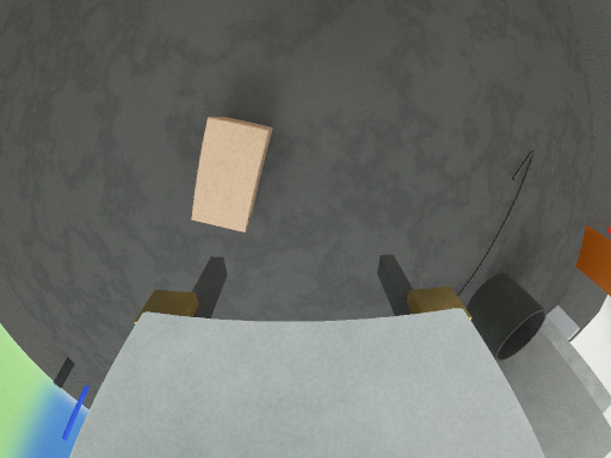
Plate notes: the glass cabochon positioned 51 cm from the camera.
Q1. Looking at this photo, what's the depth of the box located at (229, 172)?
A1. 15 cm.

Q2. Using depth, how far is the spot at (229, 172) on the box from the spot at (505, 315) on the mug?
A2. 32.5 cm.

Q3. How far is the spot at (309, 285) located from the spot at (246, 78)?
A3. 19.5 cm.

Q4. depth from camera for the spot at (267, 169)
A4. 19.4 cm.

